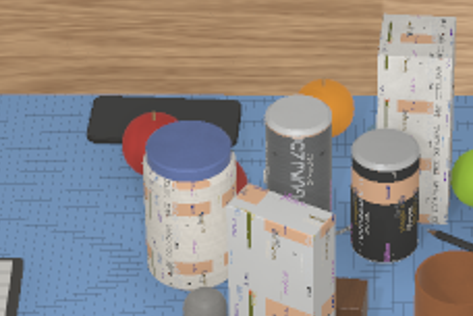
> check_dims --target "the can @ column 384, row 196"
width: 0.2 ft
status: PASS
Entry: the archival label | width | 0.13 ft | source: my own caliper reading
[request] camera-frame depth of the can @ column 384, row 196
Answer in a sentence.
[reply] The camera is 8.9 ft from the can @ column 384, row 196.
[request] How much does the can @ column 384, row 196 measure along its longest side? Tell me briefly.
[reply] 0.4 ft.
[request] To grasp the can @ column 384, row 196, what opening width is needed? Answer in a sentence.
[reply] It's 0.2 ft, as stated.
